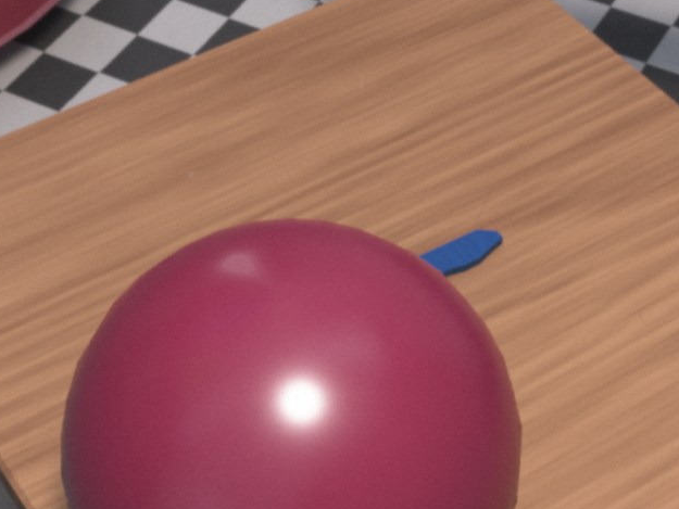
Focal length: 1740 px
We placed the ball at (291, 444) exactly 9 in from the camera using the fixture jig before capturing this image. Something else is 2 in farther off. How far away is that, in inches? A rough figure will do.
That comes to 11 in.

